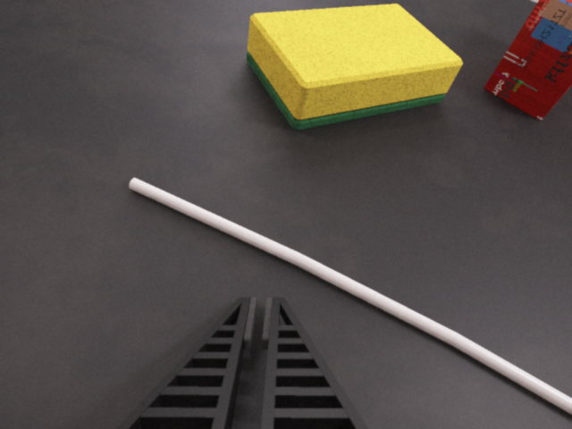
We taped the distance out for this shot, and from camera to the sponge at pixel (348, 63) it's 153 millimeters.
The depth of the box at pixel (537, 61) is 176 millimeters.
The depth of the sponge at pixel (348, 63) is 153 millimeters.
